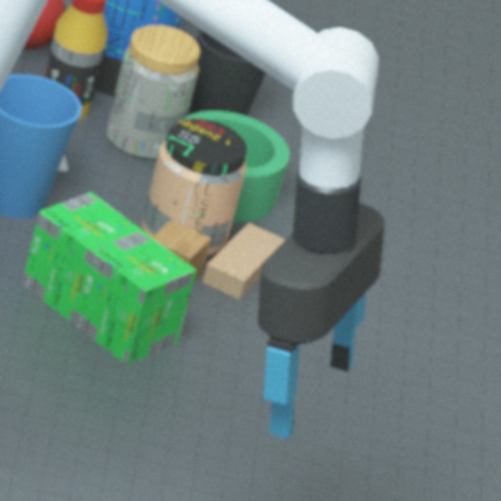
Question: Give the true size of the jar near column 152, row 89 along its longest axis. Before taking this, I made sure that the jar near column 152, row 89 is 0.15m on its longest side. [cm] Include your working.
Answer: True size = 15.0 cm (as stated)
Answer: 15.0 cm
